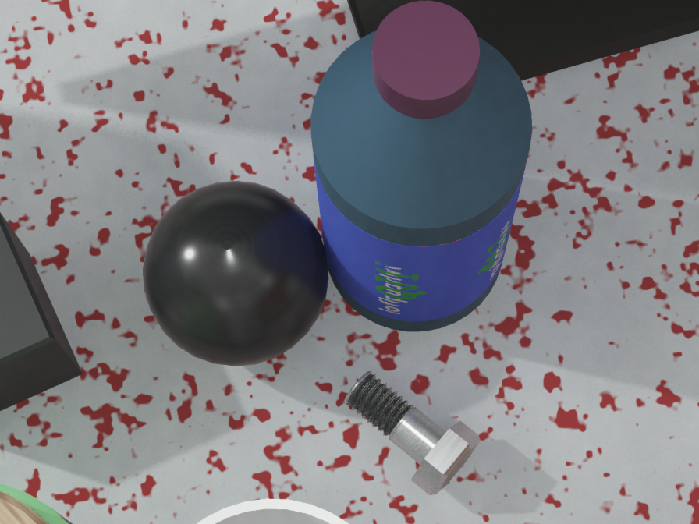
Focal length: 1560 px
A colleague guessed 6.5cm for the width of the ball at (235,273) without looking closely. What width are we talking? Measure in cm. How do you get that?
Distance from the camera ~ 55.2 cm
Endpoints: (170, 208), (300, 338)
Span in pixels = sqrt((300 - 170)**2 + (338 - 208)**2) = 184 px
Actual span = distance from the camera * span in pixels / focal length = 55.2 * 184 / 1560 = 6.5 cm
